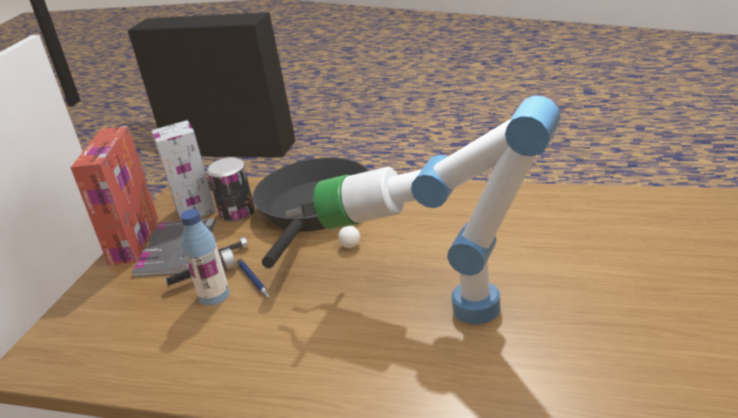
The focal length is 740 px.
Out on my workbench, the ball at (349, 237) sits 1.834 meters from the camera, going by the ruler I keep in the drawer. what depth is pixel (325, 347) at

1.562 meters

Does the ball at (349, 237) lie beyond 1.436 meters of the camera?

yes

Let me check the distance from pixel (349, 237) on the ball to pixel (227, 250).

0.303 meters

